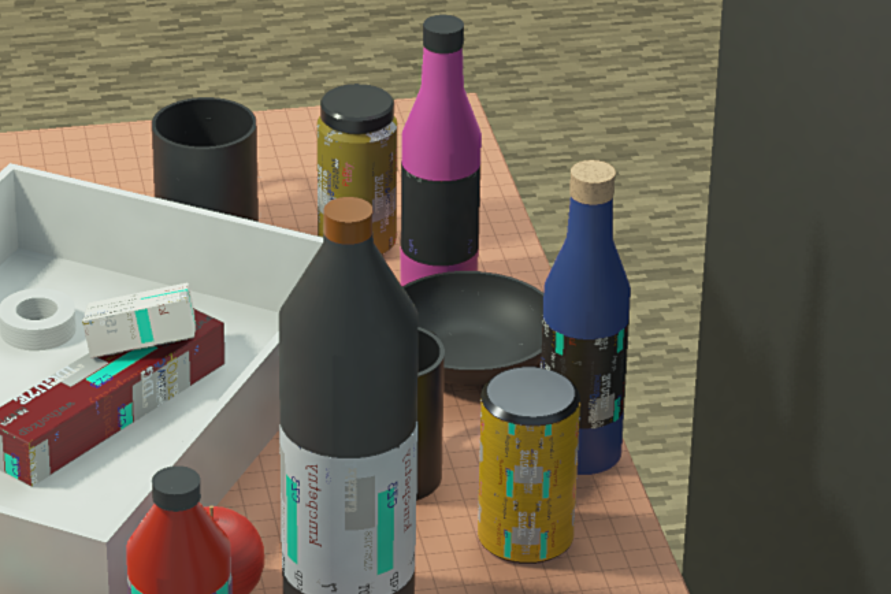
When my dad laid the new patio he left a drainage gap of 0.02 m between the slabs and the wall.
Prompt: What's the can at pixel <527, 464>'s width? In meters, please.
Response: Roughly 0.06 m.

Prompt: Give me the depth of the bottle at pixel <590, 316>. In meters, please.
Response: That's 2.14 m.

